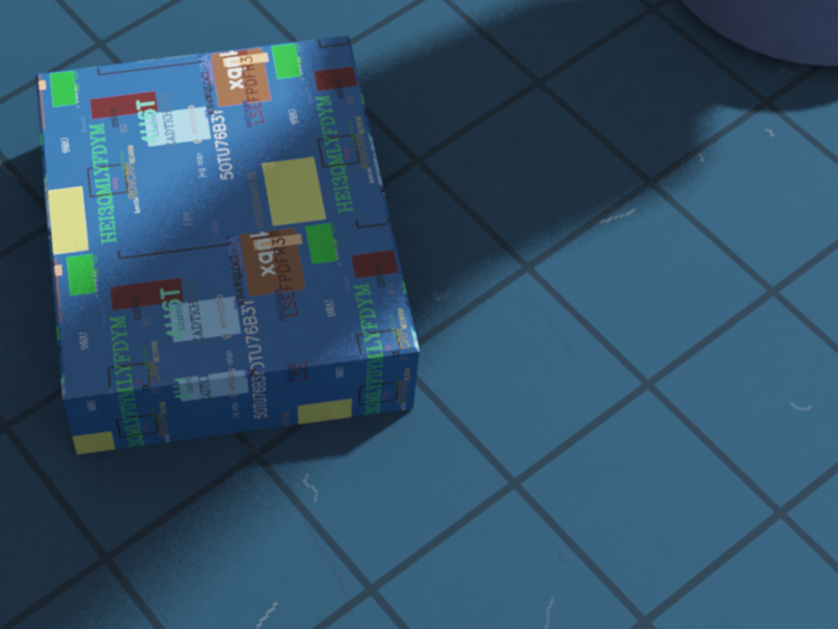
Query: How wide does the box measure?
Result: The box measures 74 mm across.
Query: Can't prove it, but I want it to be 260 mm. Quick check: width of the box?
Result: The box has a width of 74 mm.
